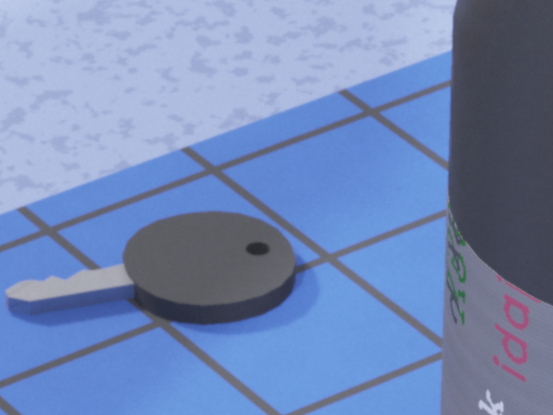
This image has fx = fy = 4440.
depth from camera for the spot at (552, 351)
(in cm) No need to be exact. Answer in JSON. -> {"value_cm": 50}
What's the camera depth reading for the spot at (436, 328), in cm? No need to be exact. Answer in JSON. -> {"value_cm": 70}
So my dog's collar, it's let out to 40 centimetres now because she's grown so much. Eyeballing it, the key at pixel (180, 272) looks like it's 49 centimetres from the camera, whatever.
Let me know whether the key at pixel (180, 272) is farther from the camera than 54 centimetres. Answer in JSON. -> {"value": true}
